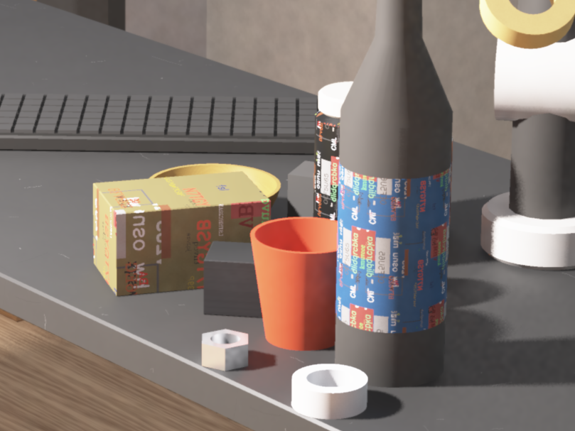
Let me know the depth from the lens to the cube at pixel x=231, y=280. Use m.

1.96 m

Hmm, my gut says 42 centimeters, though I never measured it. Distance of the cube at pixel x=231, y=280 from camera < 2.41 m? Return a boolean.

true

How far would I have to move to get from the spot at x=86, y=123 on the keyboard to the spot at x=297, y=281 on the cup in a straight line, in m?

0.53 m

